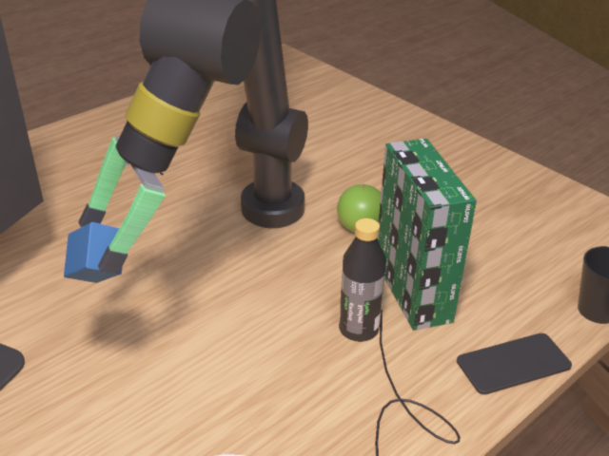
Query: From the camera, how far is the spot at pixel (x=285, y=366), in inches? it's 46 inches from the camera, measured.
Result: 46 inches
